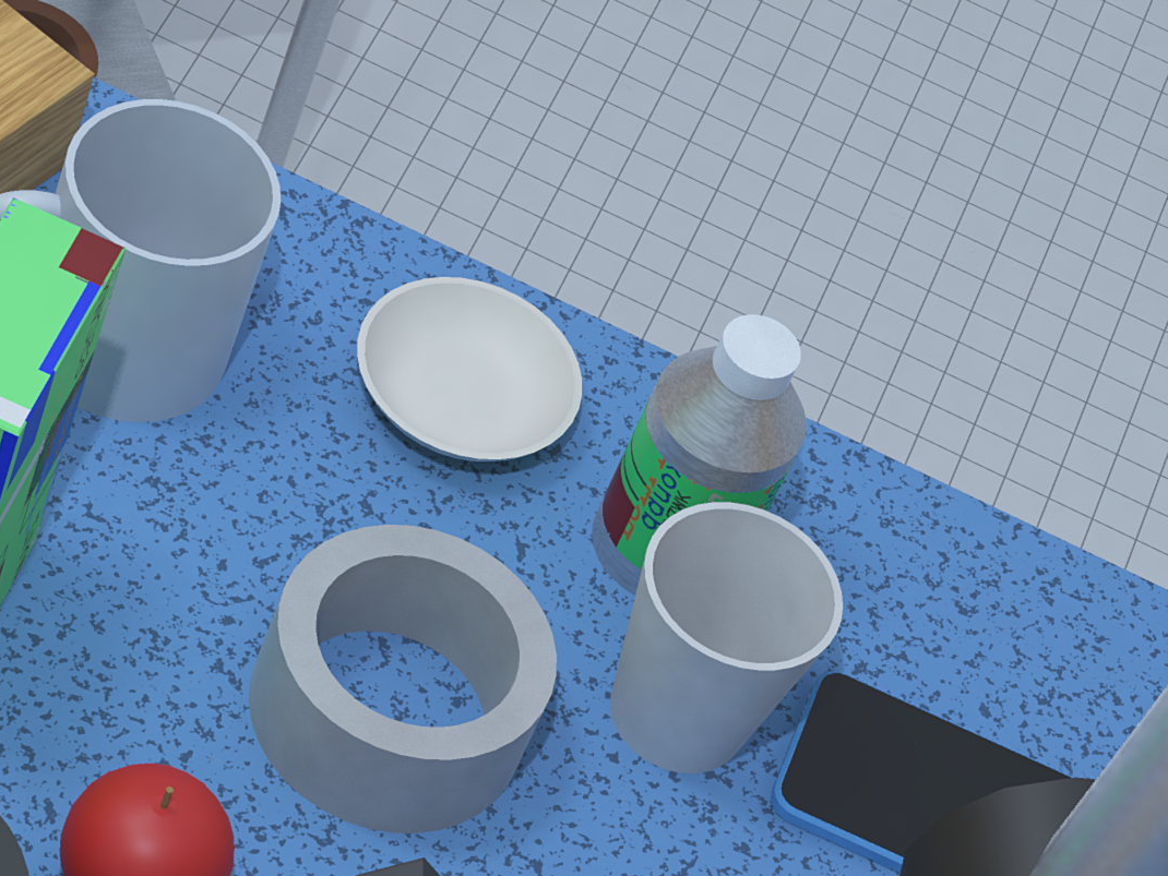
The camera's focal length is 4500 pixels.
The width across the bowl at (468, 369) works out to 0.09 meters.
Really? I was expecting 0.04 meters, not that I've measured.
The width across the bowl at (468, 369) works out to 0.09 meters.
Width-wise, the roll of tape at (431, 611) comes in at 0.1 meters.
